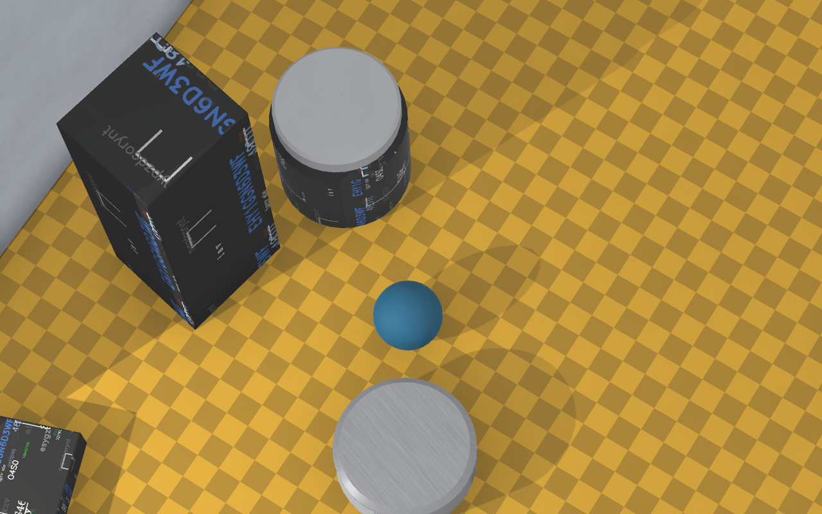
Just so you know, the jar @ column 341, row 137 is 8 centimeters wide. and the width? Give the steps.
Actual span = 8.0 cm (your figure)
There's nothing to calculate: the width is 8.0 cm.
